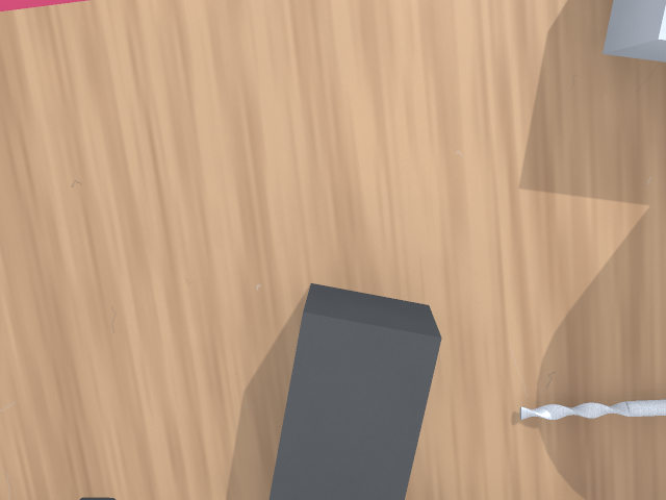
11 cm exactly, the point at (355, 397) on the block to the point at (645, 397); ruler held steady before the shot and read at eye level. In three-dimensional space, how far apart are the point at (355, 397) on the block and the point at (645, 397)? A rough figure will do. 11 cm.
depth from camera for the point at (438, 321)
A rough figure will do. 23 cm.
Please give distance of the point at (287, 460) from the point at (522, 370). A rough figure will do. 9 cm.
